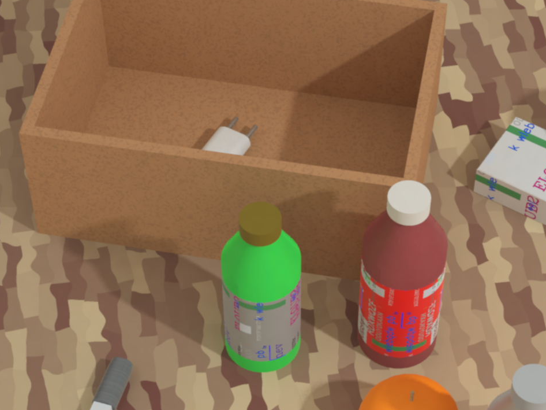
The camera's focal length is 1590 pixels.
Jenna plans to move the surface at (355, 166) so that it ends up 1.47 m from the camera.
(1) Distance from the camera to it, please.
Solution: 1.33 m.
